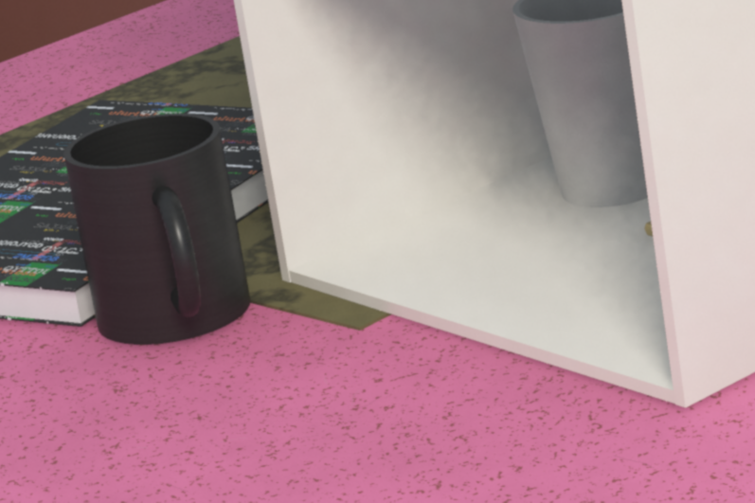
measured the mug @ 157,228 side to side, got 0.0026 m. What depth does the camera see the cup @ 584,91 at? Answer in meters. ~1.44 m
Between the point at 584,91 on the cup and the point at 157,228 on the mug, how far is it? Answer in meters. ~0.21 m
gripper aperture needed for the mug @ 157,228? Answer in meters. I think there's been a mix-up: it looks like 0.07 m, not 0.0026 m.
